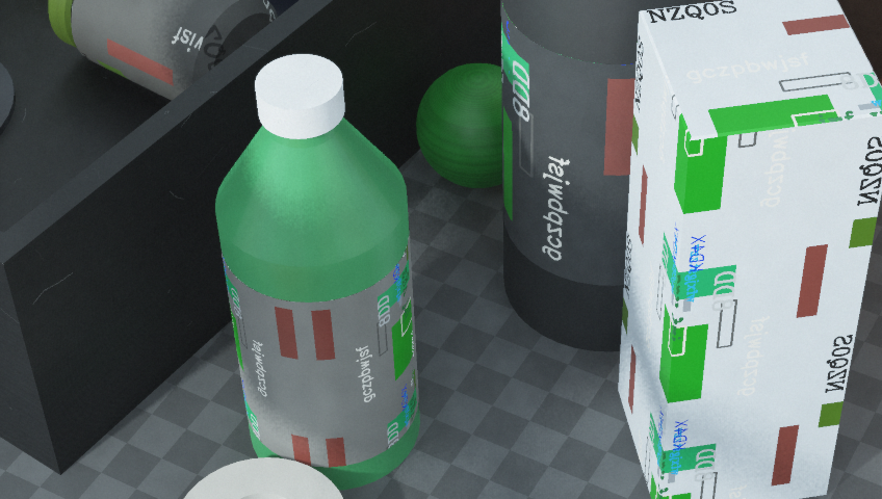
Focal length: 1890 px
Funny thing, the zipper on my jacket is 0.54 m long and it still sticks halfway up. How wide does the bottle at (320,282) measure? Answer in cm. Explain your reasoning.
Depth ~ 68.9 cm
Endpoints: (226, 278), (410, 266)
Apparent size = sqrt((410 - 226)**2 + (278 - 266)**2) = 184 px
Real size = depth * apparent size / focal length = 68.9 * 184 / 1890 = 6.7 cm
